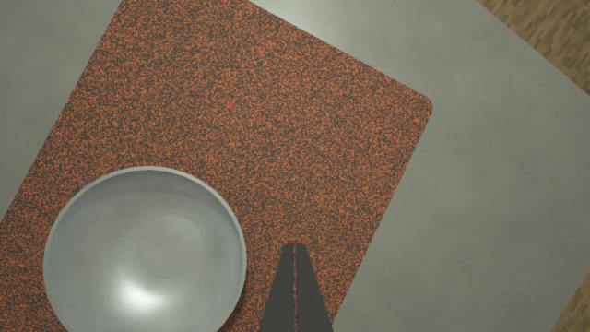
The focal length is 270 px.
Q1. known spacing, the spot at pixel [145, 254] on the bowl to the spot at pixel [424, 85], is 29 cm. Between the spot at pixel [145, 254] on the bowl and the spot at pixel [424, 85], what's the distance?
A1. 29 cm.

